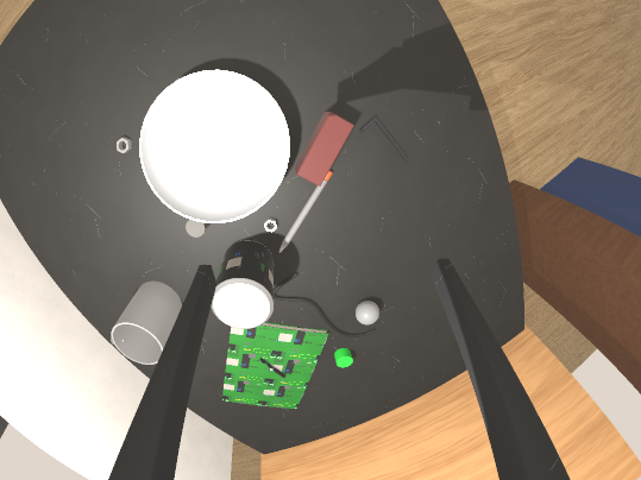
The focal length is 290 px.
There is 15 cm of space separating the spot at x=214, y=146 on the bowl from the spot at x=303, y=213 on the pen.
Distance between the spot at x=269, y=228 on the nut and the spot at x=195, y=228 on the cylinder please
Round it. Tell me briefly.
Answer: It comes to 10 cm.
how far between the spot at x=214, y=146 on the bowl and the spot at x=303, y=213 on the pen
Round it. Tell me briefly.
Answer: 15 cm, as you mentioned.
